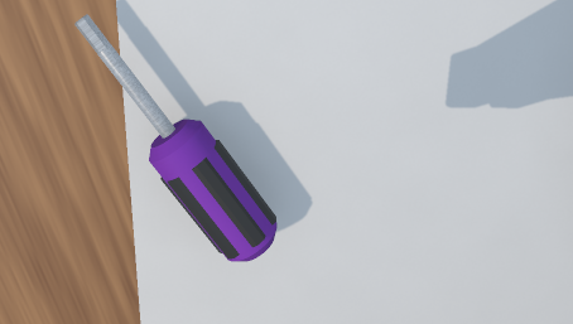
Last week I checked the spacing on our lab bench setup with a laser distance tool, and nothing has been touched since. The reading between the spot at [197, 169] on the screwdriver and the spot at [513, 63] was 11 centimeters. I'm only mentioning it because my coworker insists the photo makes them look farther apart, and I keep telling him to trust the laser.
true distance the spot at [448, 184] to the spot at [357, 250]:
4 centimeters
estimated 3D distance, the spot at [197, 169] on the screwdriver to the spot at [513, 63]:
11 centimeters
